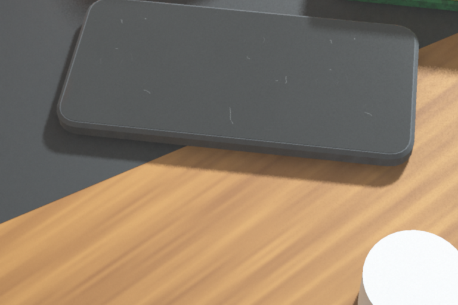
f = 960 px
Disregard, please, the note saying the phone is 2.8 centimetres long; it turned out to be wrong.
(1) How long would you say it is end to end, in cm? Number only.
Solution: 14.3
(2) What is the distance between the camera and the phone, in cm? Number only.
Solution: 39.5
